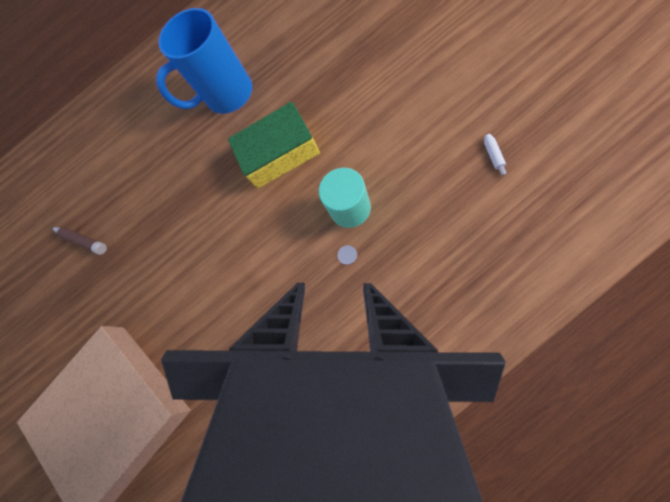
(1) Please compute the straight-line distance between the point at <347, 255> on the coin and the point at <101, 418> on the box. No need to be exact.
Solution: 32 centimeters
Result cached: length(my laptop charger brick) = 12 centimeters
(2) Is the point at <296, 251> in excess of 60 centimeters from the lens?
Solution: no
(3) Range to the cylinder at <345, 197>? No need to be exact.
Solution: 36 centimeters
